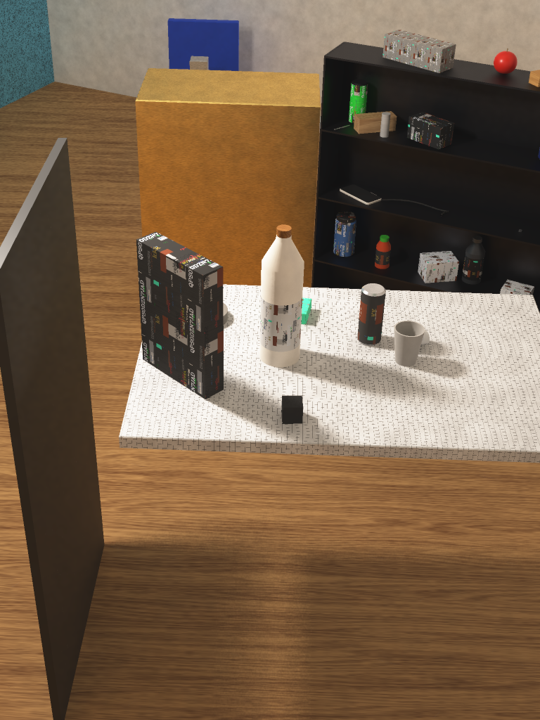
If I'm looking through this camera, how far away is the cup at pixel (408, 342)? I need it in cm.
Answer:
That's 215 cm.
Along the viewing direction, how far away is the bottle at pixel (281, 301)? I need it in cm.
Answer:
About 209 cm from the camera.
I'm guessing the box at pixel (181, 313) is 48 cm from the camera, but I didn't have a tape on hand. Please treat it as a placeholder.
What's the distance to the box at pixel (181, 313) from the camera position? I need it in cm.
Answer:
Roughly 202 cm from the viewpoint.
